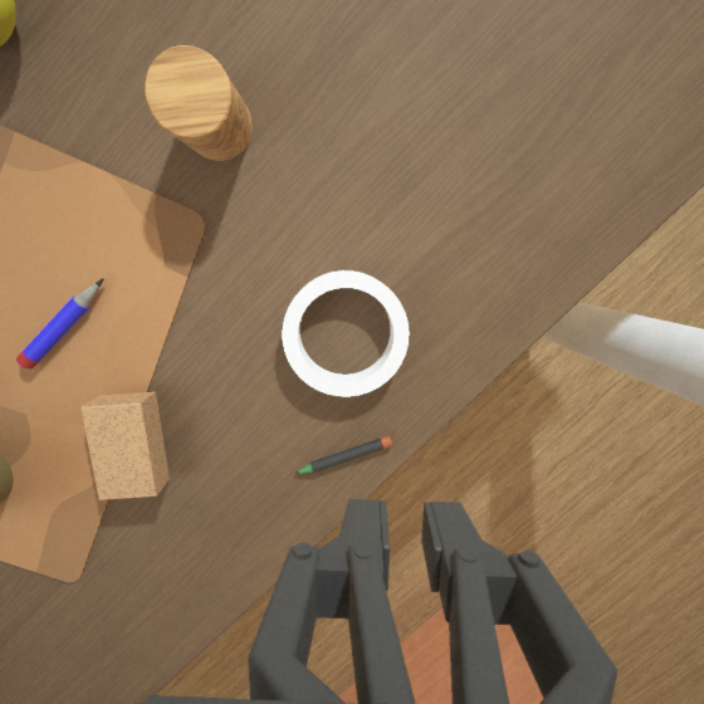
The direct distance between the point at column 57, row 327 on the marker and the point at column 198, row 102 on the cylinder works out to 206 millimetres.
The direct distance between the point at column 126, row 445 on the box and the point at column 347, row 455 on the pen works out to 179 millimetres.
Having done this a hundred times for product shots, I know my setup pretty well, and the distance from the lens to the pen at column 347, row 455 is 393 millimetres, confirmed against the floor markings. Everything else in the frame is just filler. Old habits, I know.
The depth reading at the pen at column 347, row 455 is 393 millimetres.
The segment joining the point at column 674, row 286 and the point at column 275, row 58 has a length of 1250 millimetres.
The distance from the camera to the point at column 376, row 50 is 333 millimetres.
